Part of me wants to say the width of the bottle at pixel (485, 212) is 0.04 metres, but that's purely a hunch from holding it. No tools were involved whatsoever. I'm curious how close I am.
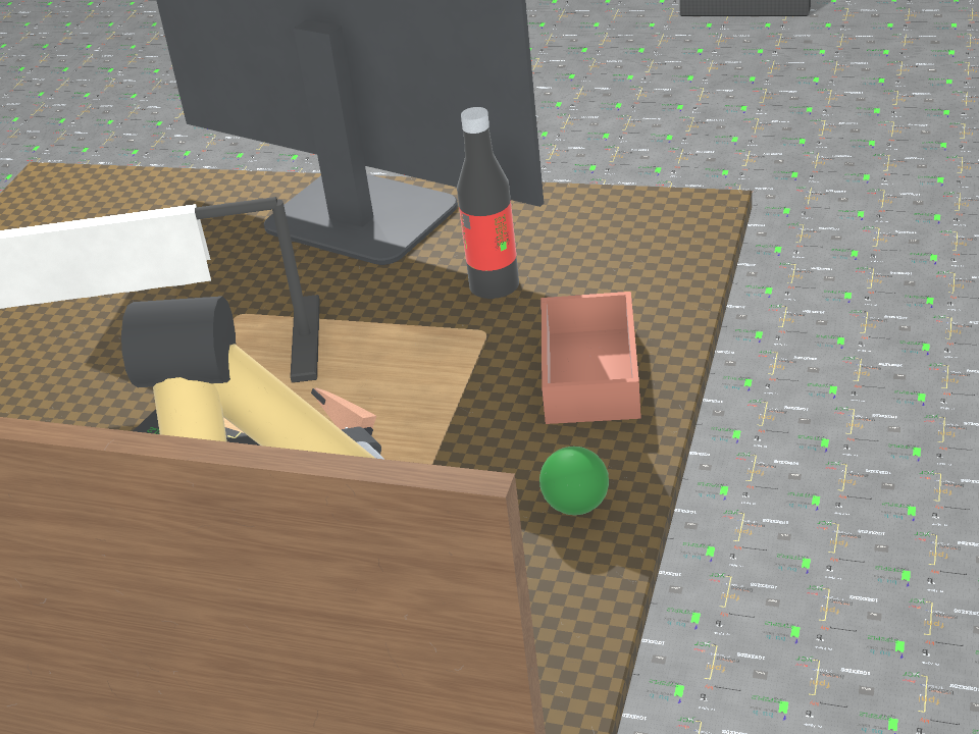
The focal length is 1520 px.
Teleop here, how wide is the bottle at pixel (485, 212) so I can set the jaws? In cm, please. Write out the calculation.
Depth ≈ 173.4 cm
Opposite edges: (458, 205), (510, 199)
Size in the image = √((510 − 458)² + (205 − 199)²) = 52 px
Actual size = depth × size in the image / focal length = 173.4 × 52 / 1520 = 5.9 cm
